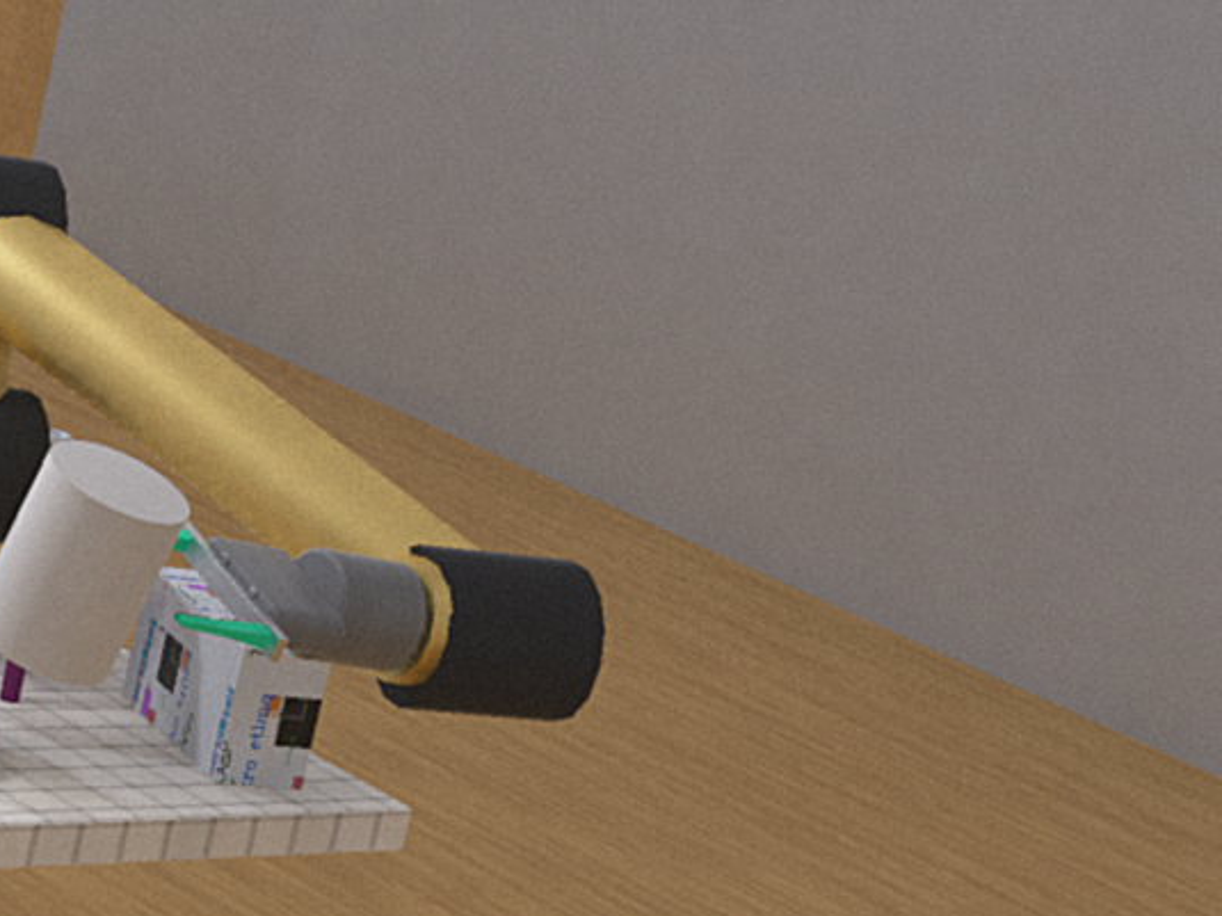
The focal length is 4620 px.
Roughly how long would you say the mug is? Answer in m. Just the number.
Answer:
0.13
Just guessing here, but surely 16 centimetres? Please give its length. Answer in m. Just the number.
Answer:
0.13
